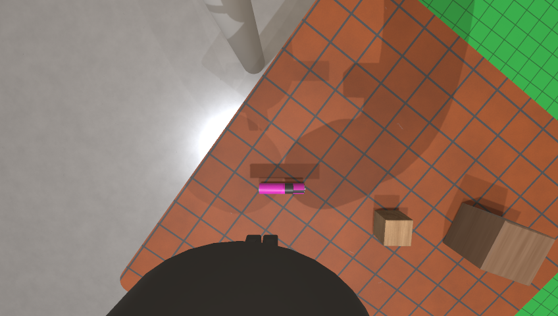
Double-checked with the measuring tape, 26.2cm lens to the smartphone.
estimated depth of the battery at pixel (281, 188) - 21.4cm
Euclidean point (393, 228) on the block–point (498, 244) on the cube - 7.9cm
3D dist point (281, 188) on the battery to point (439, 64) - 18.7cm
